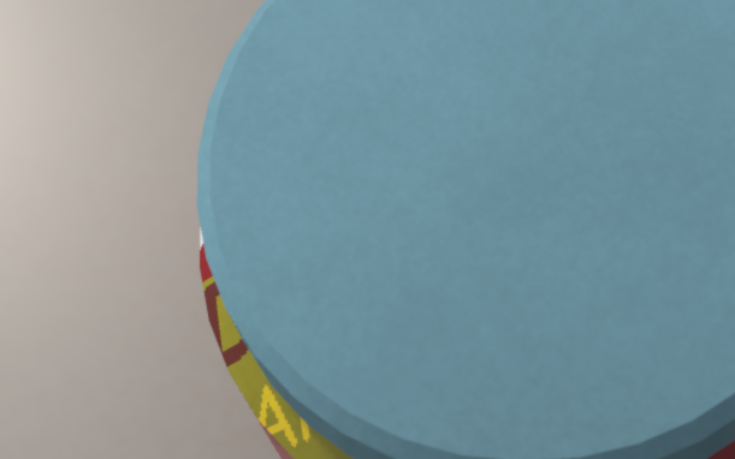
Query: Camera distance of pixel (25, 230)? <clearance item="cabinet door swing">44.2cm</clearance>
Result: 32.3cm
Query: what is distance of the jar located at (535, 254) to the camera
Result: 18.7cm
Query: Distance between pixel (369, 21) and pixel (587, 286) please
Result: 4.4cm
